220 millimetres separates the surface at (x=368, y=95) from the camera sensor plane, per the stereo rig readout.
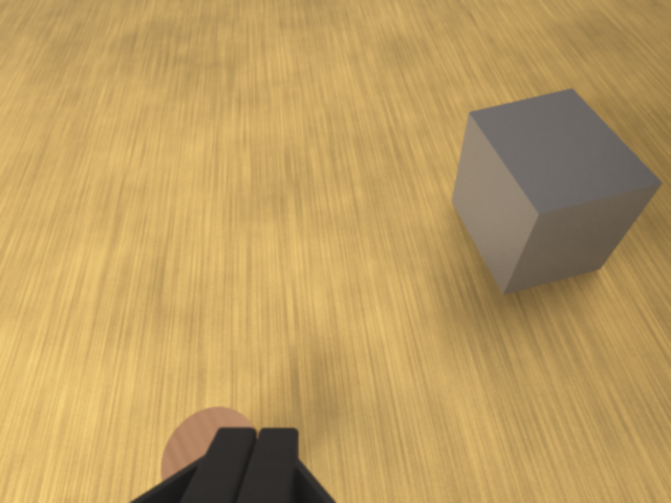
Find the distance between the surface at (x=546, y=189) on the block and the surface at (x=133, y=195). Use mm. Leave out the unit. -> 159
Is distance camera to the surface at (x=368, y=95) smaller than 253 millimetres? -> Yes.
